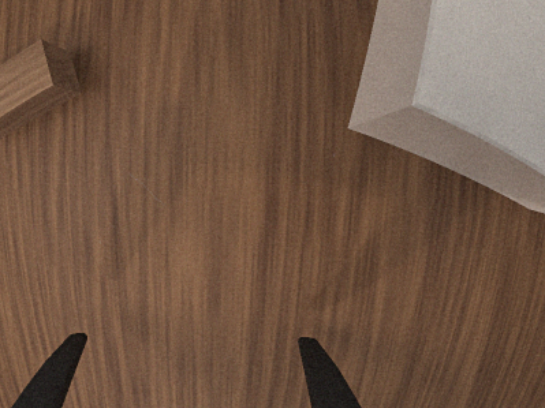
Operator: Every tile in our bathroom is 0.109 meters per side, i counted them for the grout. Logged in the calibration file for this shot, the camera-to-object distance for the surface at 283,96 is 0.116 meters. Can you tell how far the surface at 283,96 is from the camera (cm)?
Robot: 11.6cm.
